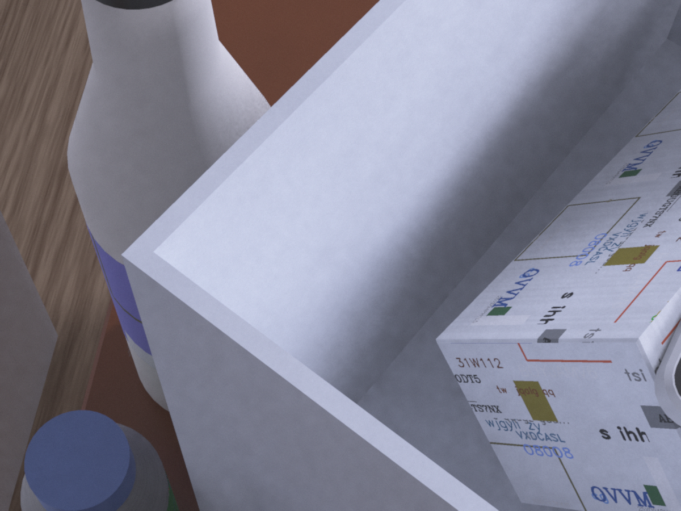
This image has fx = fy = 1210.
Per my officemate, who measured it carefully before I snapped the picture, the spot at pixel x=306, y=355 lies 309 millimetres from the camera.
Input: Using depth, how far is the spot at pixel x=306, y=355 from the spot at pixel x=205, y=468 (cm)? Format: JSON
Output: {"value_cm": 4.4}
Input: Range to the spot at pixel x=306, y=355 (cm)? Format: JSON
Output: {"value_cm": 30.9}
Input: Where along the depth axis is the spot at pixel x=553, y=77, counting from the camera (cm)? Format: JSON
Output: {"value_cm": 35.2}
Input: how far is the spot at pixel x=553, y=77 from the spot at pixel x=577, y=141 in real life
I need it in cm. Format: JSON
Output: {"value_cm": 8.8}
